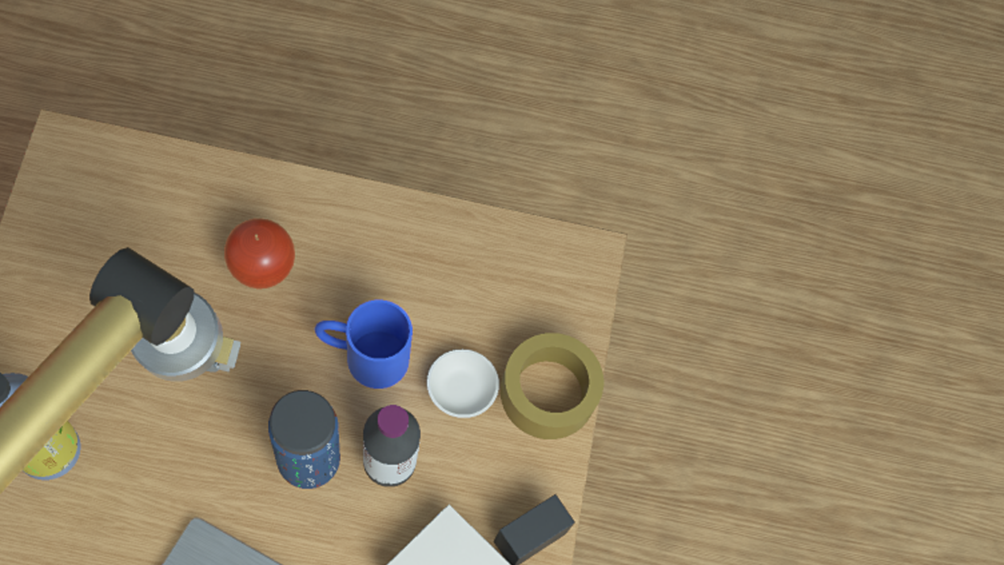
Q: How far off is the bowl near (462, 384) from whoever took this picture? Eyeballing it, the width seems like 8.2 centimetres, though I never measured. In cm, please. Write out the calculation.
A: Physical size ~ 7.9 cm
Edges: (427, 384), (498, 384)
Size in pixels = 498 - 427 = 71 px
Focal length ~ 1210 px
Depth = focal length * physical size / size in pixels = 1210 * 7.9 / 71 = 134.6 cm
